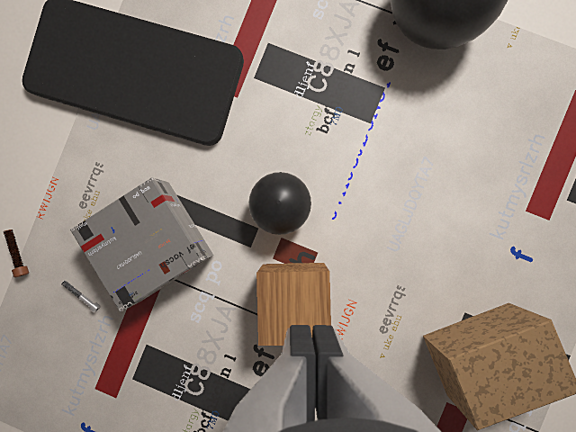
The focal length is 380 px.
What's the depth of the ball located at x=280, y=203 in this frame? Roughly 22 centimeters.
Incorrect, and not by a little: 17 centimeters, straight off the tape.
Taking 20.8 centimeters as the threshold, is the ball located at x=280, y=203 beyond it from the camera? No.
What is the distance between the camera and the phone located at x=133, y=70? Roughly 19.7 centimeters.
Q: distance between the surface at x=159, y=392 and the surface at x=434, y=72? Roughly 22.5 centimeters.
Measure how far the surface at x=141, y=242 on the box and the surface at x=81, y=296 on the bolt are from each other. Roughly 5.6 centimeters.
